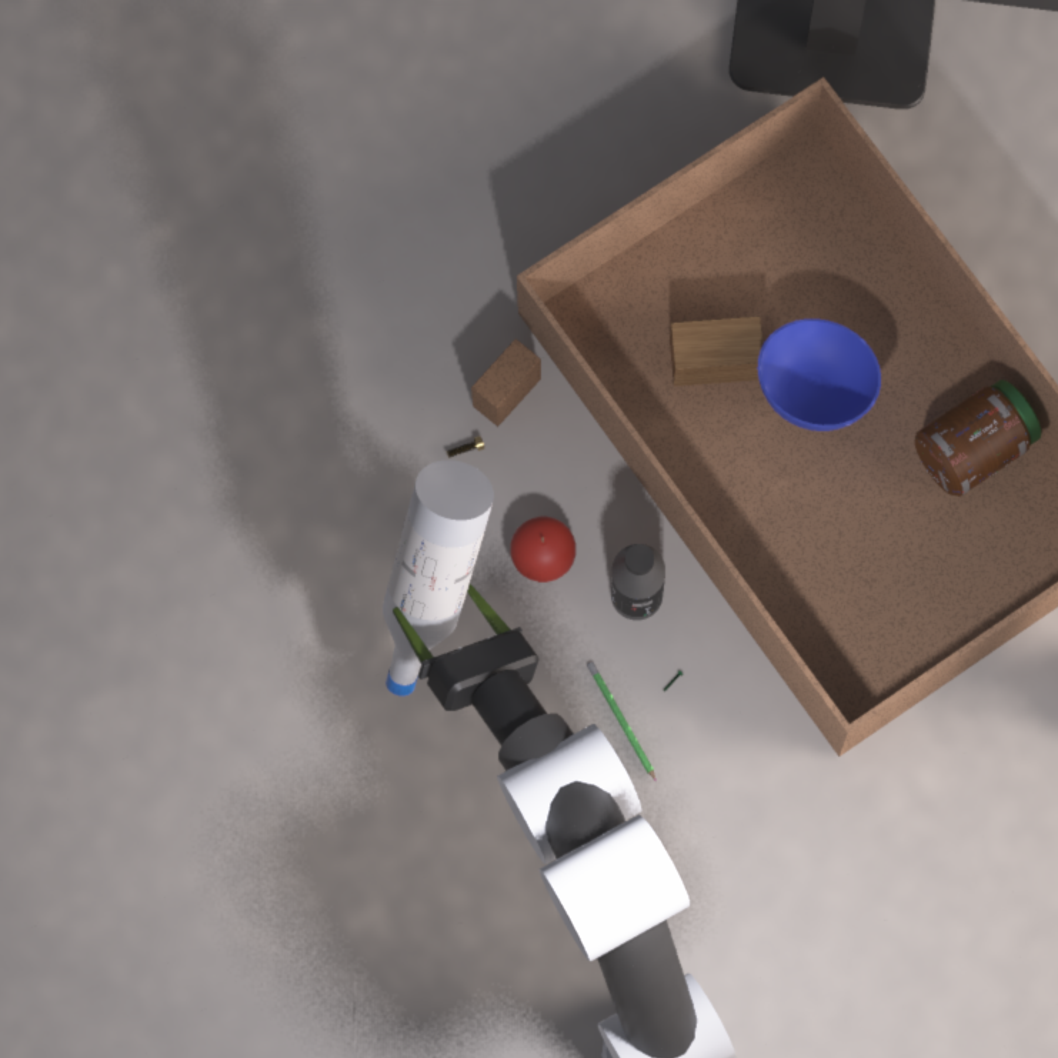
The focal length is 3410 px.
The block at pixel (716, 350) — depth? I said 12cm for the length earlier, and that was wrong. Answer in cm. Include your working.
True size ≈ 9.6 cm
Opposite edges: (672, 354), (761, 347)
Size in the image = √((761 - 672)² + (354 - 347)²) = 89 px
Distance from the camera = focal length · true size / size in the image = 3410 · 9.6 / 89 = 367.8 cm
